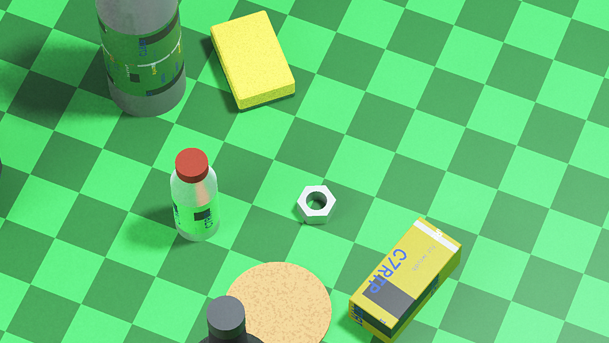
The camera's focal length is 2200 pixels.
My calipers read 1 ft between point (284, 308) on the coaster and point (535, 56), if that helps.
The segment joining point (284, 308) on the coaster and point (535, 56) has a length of 1 ft.
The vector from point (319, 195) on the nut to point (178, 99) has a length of 0.5 ft.
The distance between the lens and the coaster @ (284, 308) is 5.5 ft.
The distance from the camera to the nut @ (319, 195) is 5.6 ft.
